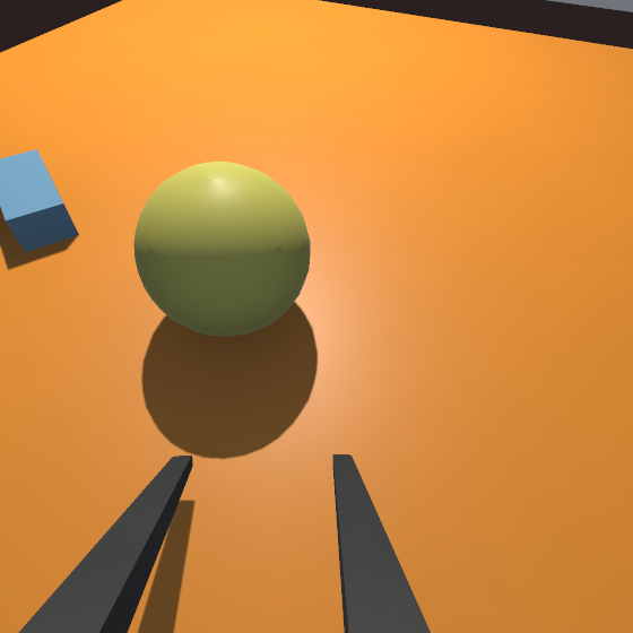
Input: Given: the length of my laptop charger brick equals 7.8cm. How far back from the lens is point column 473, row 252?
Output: Roughly 22.5cm.
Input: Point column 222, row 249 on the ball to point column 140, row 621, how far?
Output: Roughly 11cm.
